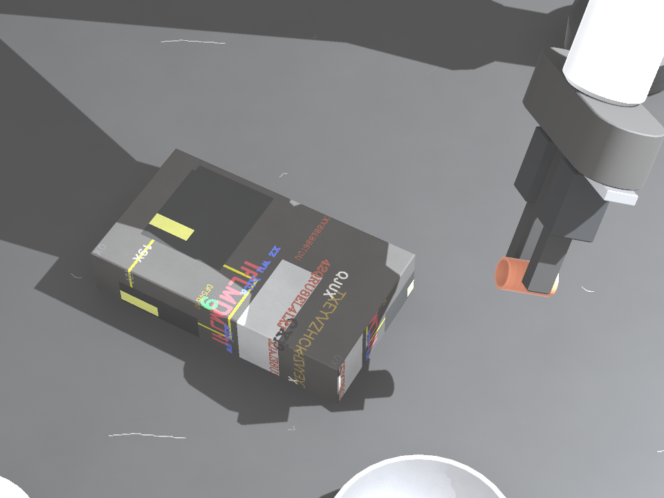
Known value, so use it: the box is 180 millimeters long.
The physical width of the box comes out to 105 millimeters.
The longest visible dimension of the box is 180 millimeters.
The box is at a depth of 1033 millimeters.
